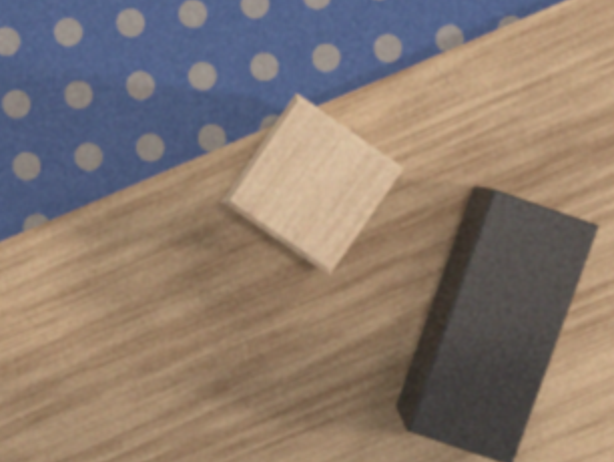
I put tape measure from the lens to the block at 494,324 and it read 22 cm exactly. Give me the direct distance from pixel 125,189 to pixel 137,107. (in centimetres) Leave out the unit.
2.3
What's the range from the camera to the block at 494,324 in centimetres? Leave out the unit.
22
